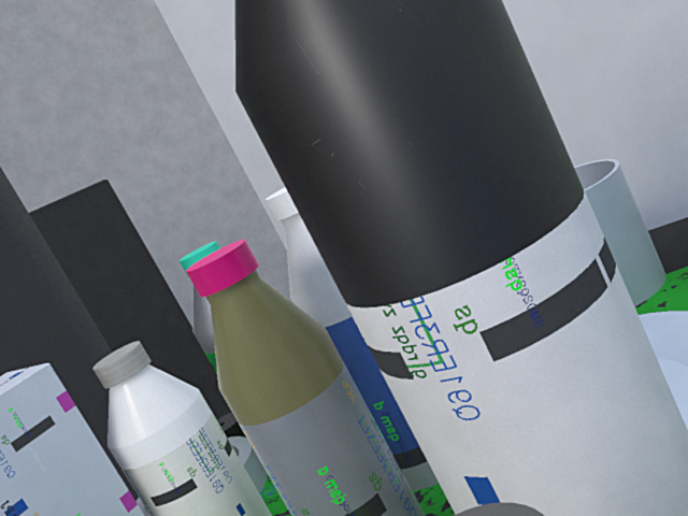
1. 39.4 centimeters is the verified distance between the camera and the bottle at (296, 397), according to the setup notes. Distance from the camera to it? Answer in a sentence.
The camera is separated from the bottle at (296, 397) by 39.4 centimeters.
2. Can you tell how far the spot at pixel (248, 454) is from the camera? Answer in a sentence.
The camera is separated from the spot at pixel (248, 454) by 64.8 centimeters.
